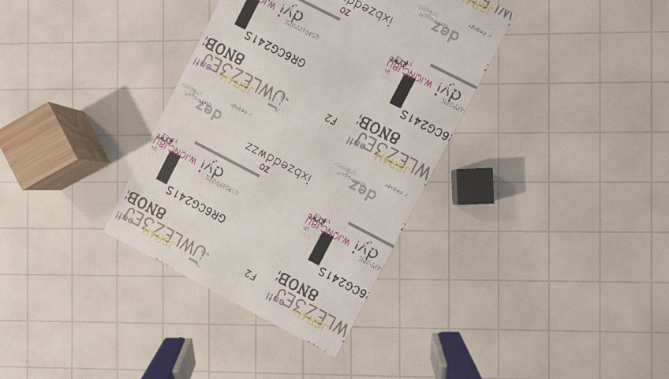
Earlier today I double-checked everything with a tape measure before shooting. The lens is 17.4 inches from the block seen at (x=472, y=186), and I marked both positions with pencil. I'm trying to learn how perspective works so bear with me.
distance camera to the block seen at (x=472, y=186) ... 17.4 inches
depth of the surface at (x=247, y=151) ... 19.1 inches
